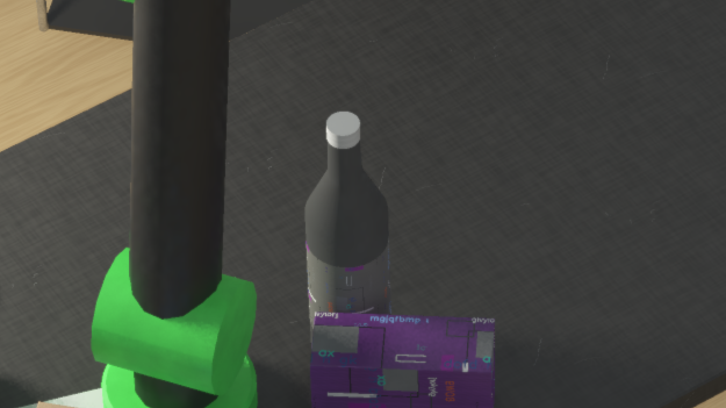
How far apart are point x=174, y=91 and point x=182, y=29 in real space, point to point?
0.07 meters.
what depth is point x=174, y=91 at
4.31 meters.
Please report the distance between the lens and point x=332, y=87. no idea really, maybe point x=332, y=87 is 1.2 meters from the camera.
4.88 meters.
